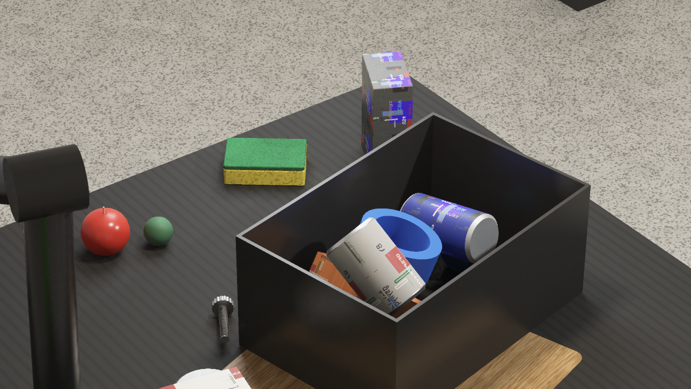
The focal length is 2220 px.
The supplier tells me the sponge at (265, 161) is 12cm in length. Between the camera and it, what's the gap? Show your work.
Physical size ≈ 12.0 cm (from the question)
Endpoints: (224, 160), (306, 162)
Size in the image = √((306 - 224)² + (162 - 160)²) = 82 px
Distance = focal length · physical size / size in the image = 2220 · 12.0 / 82 = 324.9 cm
